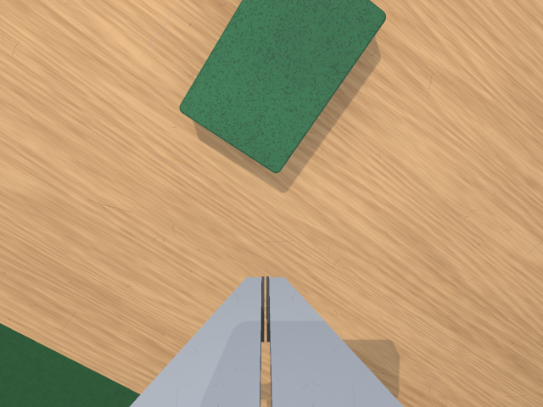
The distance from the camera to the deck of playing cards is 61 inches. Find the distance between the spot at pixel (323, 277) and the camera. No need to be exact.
11 inches
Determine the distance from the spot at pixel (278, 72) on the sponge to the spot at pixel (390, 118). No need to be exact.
3 inches
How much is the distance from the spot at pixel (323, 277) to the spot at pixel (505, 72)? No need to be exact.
7 inches
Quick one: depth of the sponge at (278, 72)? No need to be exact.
8 inches
